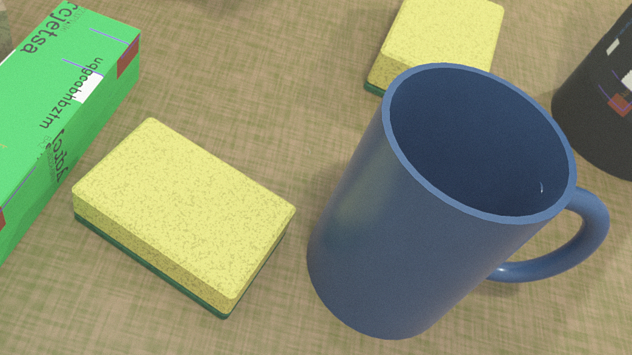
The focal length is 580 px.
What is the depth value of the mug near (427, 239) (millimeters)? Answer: Around 205 mm
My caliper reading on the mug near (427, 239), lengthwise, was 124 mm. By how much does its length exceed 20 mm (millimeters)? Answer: 104 mm
